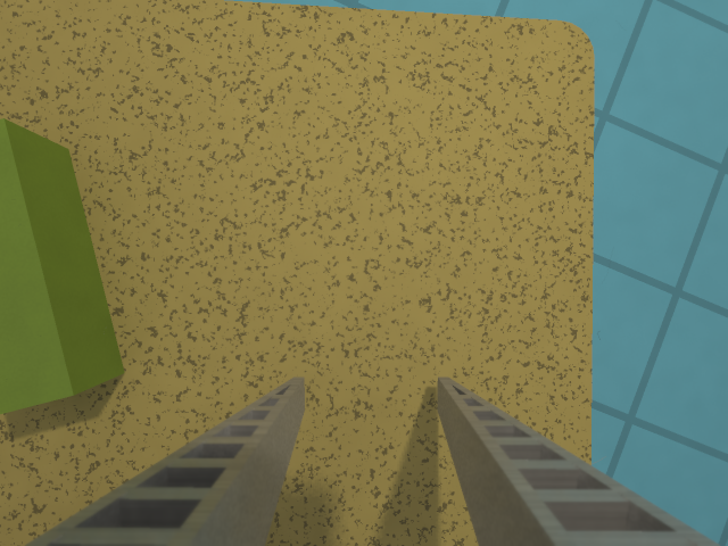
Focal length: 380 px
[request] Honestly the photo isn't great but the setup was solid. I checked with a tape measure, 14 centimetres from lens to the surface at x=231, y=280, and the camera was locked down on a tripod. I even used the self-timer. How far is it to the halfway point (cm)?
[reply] 7
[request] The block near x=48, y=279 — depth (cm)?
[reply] 11.2
